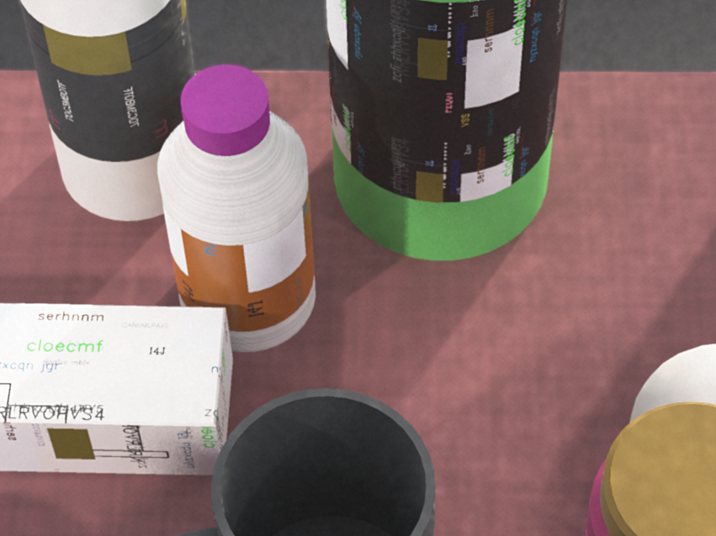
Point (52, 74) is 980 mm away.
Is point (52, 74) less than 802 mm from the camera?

No.

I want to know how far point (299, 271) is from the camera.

Around 989 mm.

